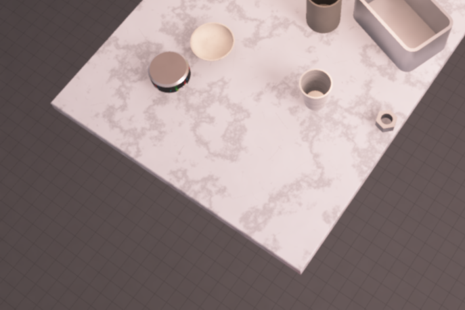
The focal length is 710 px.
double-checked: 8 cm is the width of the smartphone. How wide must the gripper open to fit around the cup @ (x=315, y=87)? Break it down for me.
Distance from the camera ≈ 143.9 cm
Edges: (300, 89), (331, 89)
Apparent size = 331 − 300 = 31 px
Actual size = distance from the camera × apparent size ÷ focal length = 143.9 × 31 ÷ 710 = 6.3 cm
